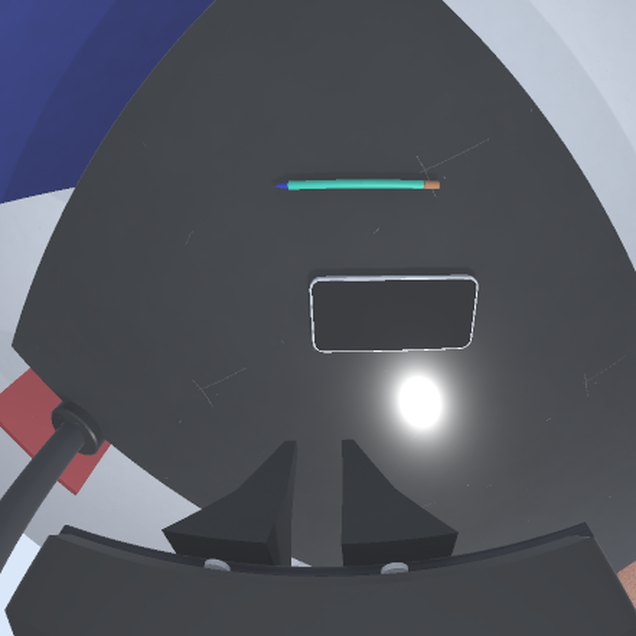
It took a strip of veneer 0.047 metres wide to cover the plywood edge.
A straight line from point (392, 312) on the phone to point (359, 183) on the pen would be 0.121 metres long.
